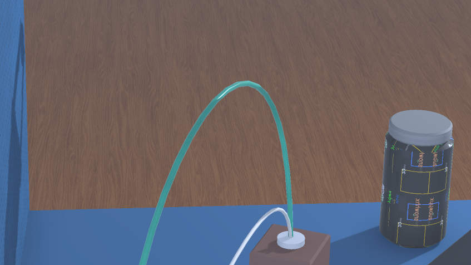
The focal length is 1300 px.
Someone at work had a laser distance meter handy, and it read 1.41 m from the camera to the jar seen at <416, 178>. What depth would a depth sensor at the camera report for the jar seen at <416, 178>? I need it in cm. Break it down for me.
Depth = 141.0 cm (given)
Answer: 141.0 cm
